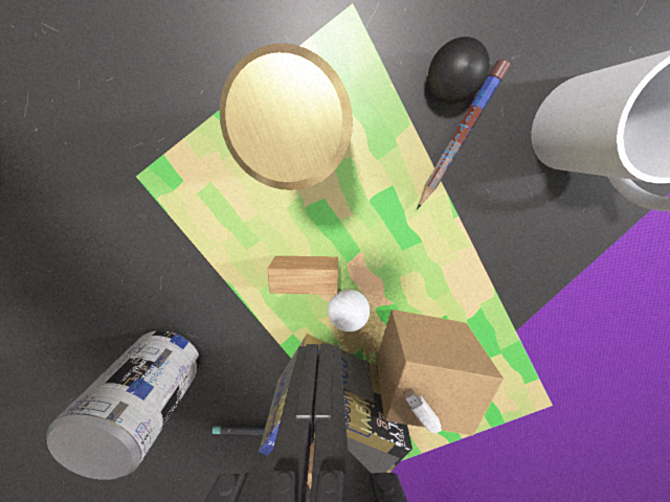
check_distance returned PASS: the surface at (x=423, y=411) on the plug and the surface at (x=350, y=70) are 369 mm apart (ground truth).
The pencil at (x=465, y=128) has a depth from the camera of 297 mm.
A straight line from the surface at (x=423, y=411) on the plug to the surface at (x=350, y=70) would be 369 mm long.
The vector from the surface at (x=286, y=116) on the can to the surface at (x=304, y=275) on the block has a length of 210 mm.
